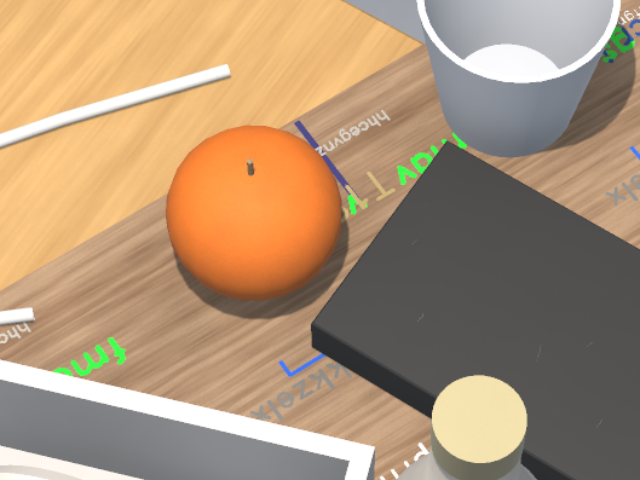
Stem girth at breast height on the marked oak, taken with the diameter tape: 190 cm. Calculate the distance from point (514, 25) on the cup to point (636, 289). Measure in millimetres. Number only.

143

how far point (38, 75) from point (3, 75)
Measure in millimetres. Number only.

16

